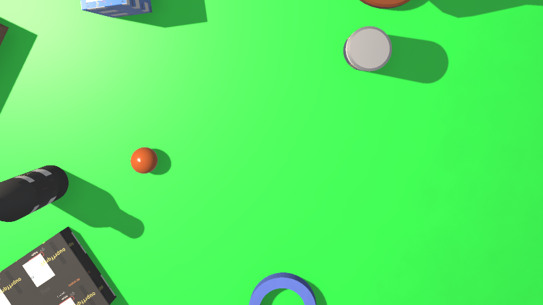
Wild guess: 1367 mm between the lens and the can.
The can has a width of 70 mm.
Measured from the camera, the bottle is 846 mm away.
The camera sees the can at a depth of 875 mm.
